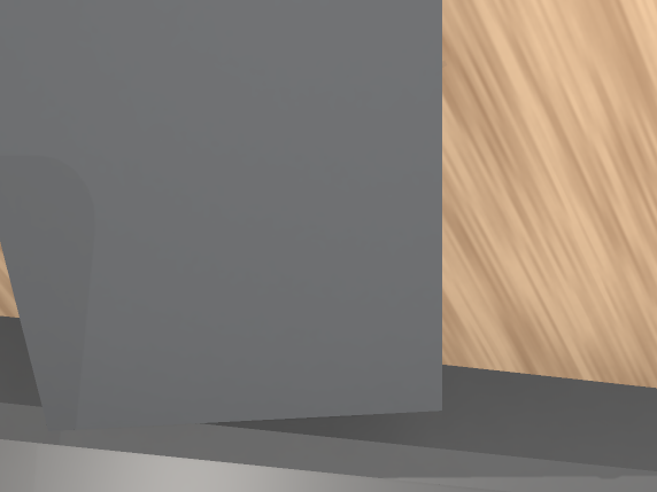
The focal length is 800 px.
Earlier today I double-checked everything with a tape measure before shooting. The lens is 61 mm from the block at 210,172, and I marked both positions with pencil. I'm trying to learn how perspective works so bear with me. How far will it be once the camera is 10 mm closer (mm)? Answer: 51
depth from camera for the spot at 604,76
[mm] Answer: 81
